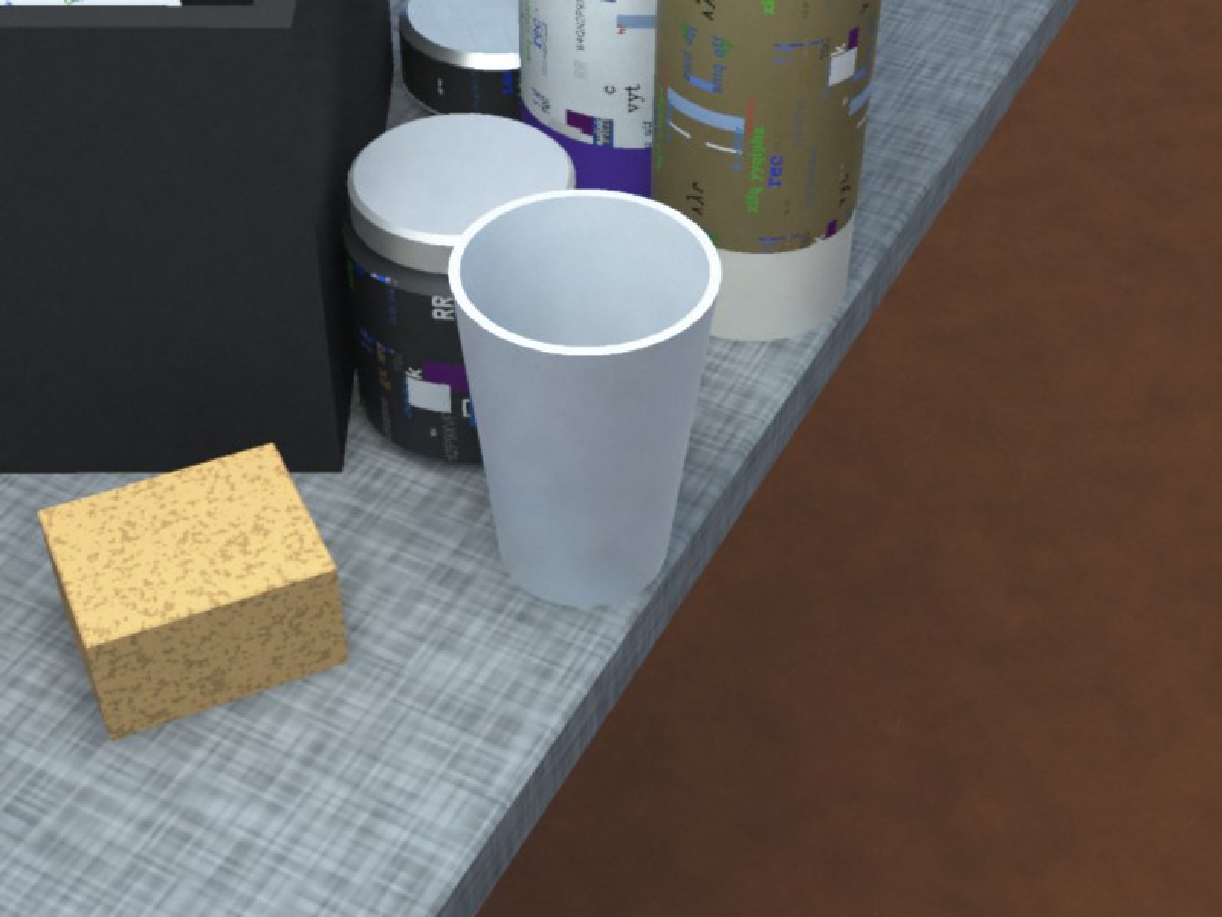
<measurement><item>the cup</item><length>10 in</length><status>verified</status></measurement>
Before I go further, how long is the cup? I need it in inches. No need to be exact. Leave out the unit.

10

